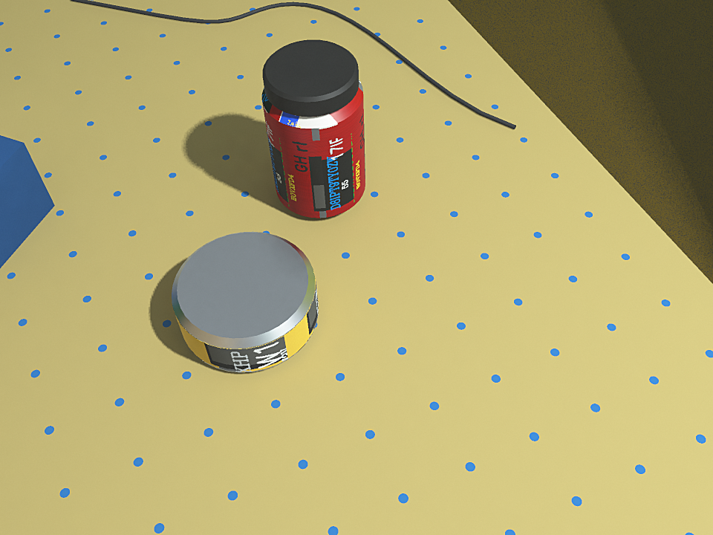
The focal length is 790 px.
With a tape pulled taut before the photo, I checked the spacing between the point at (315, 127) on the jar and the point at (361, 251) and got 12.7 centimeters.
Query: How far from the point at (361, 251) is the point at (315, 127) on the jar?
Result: I get 12.7 centimeters.
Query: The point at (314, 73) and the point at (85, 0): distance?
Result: I get 45.7 centimeters.
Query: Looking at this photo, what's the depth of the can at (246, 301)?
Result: The depth is 61.5 centimeters.
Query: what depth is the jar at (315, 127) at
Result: 63.2 centimeters.
